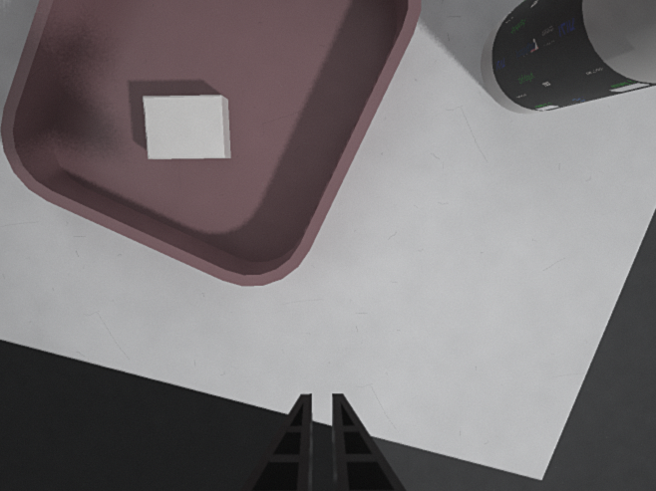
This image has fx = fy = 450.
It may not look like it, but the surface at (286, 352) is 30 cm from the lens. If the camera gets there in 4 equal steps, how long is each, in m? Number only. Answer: 0.075
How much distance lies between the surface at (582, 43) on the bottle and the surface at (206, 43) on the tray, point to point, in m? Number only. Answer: 0.194
